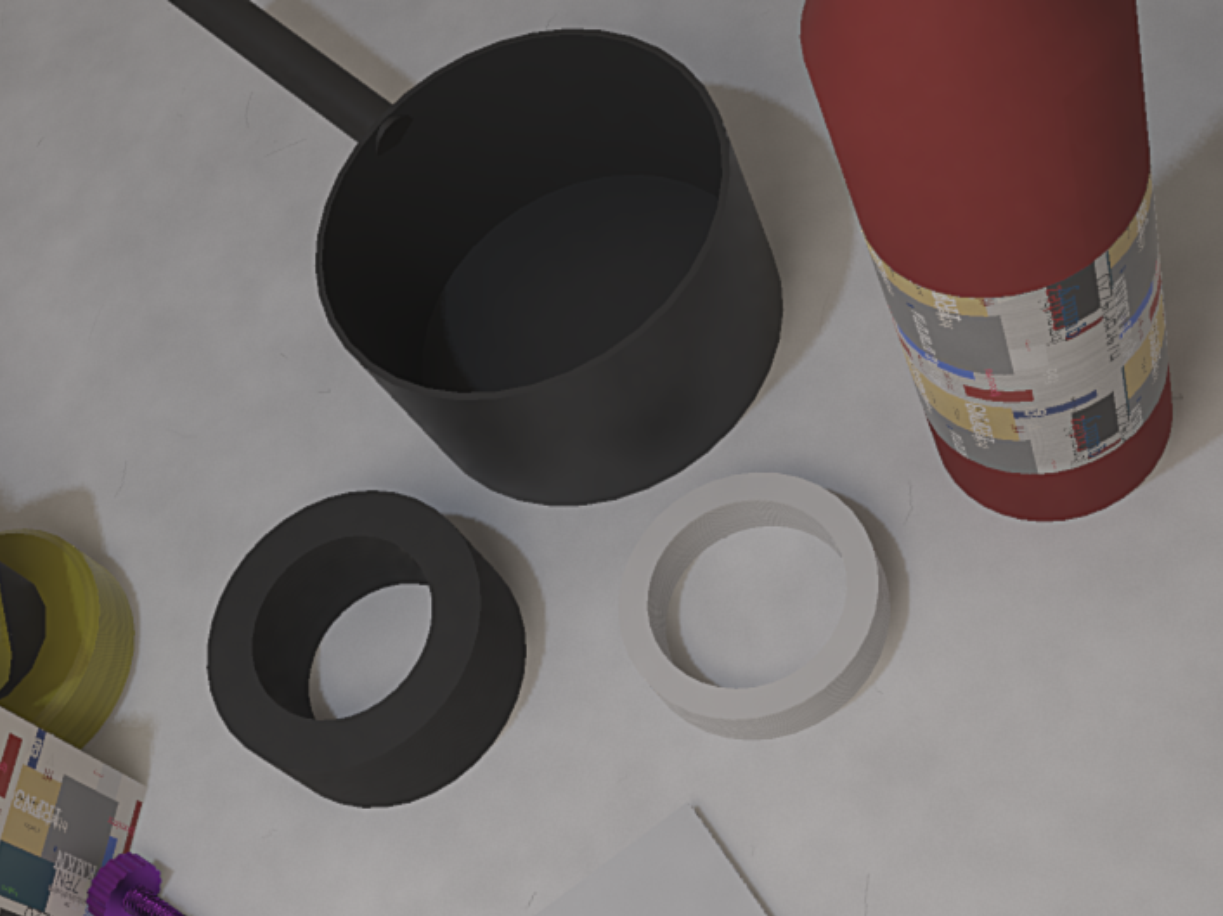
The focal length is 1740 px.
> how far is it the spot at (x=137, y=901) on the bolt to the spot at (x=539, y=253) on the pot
Around 32.1 cm.
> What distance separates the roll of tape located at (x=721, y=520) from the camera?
Around 67.2 cm.
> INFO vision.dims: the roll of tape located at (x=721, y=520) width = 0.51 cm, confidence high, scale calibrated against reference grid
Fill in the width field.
Roughly 9.7 cm. The 0.51 cm figure must have the wrong number or unit.
